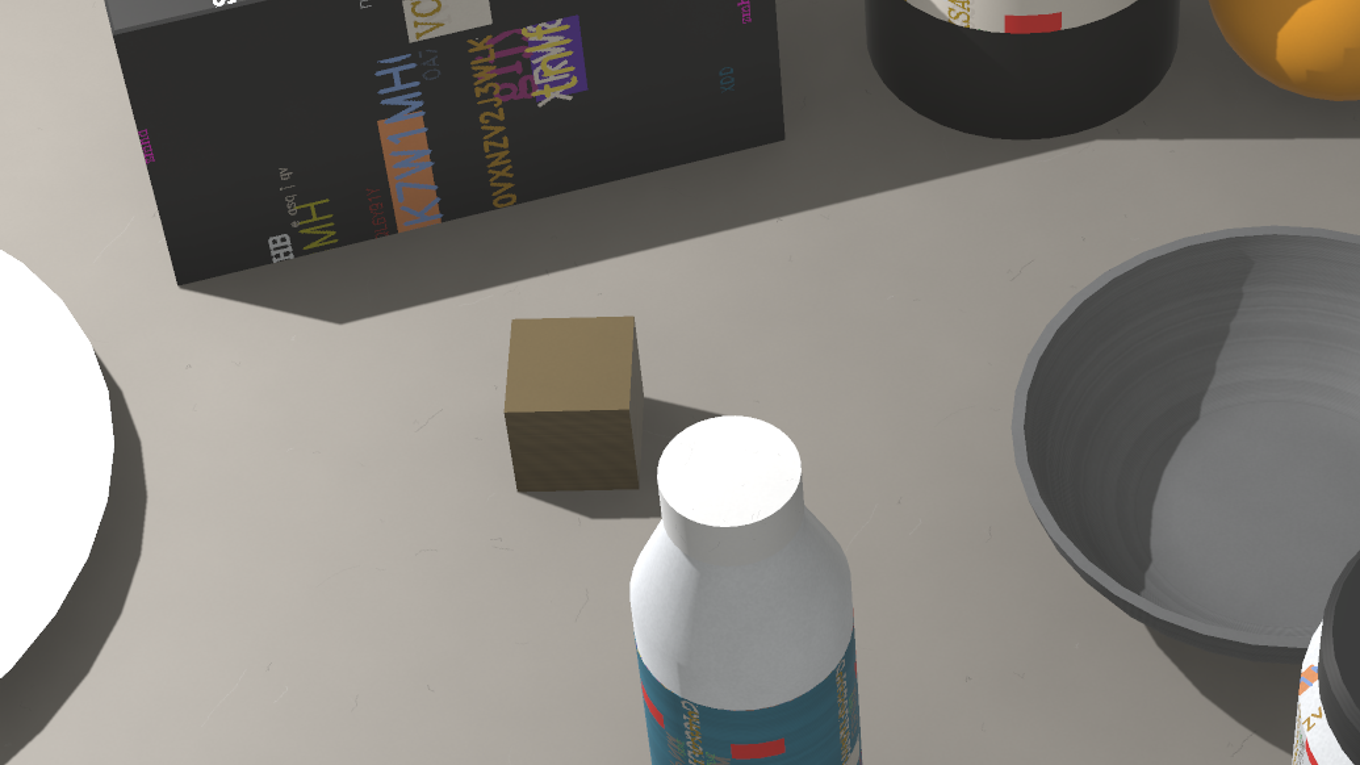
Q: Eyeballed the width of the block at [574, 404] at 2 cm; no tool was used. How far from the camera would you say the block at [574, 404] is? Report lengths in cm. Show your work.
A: Real size: about 3.4 cm
Endpoints: (505, 404), (643, 404)
Size in the image = 643 - 505 = 138 px
Focal length: about 3630 px
Depth = focal length * real size / size in the image = 3630 * 3.4 / 138 = 89.4 cm
